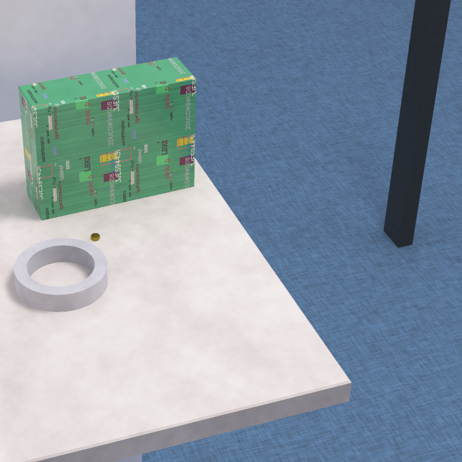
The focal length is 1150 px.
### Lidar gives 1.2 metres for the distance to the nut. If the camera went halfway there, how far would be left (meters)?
0.6 metres.

